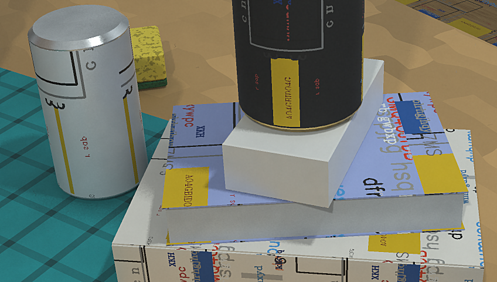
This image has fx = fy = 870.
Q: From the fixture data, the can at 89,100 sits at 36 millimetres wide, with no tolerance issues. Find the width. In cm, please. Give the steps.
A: Physical size ≈ 3.6 cm (your figure)
Answer: 3.6 cm
